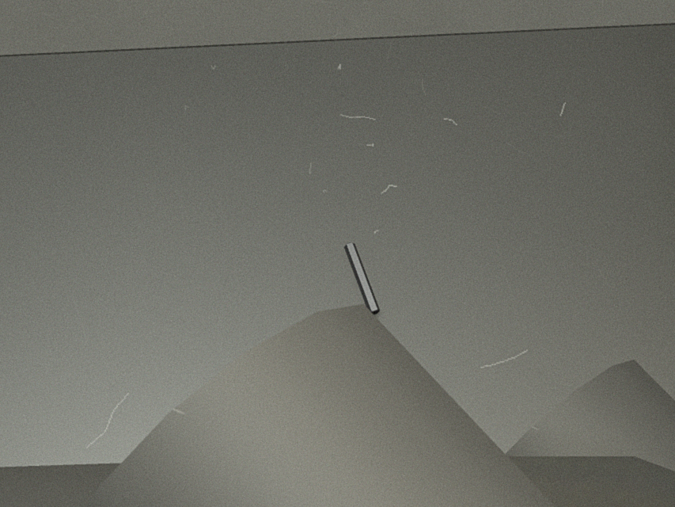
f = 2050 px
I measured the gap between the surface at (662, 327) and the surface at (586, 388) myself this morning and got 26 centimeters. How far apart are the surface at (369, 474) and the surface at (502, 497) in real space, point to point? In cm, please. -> It comes to 3.5 cm.
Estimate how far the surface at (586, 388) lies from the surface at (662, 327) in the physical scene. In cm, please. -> According to the information above, 26 cm.
